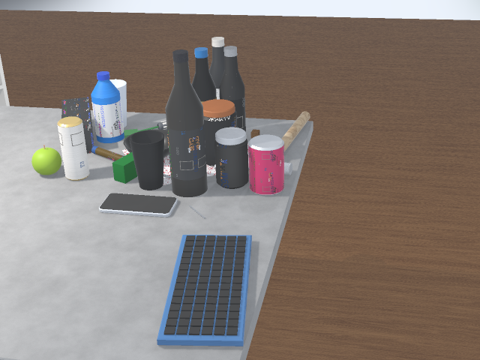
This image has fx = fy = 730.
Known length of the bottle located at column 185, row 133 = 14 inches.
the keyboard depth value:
54.4 inches
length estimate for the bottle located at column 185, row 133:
14 inches
